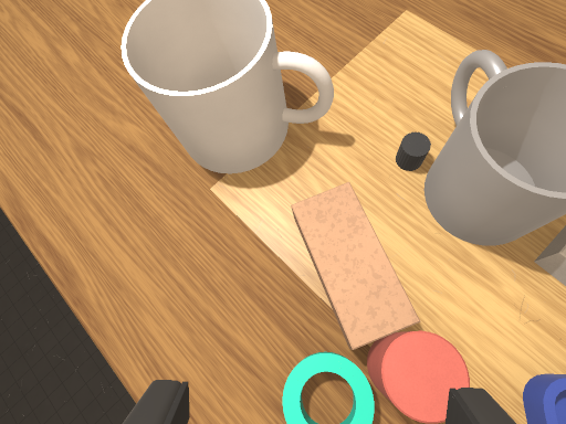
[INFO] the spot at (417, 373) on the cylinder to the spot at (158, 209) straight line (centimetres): 21.1
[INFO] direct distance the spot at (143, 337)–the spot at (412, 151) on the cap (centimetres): 22.7
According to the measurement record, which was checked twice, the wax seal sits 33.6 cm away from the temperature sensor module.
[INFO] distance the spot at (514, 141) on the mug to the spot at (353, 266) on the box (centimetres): 14.5
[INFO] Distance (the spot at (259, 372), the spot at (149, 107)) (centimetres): 23.7
